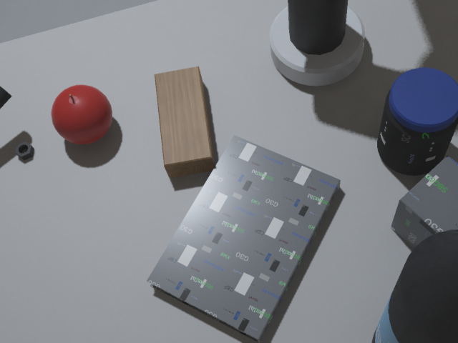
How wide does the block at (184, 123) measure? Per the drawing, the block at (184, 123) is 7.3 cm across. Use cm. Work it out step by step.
True span = 7.3 cm (your figure)
Answer: 7.3 cm
